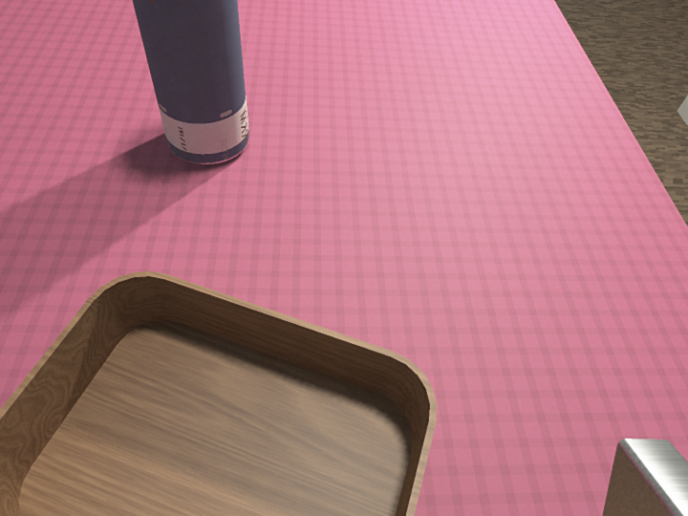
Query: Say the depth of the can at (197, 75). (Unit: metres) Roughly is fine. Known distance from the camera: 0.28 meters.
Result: 0.28 meters.
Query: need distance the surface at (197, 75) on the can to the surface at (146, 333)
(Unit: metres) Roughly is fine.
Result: I get 0.14 meters.
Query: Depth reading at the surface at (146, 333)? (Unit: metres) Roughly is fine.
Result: Depth: 0.25 meters.
